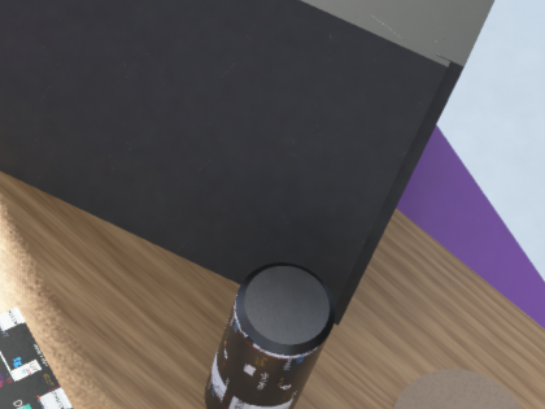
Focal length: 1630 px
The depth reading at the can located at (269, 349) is 84.4 cm.
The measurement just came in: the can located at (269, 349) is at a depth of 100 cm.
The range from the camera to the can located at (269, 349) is 100 cm.
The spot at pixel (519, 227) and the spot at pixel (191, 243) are 126 cm apart.
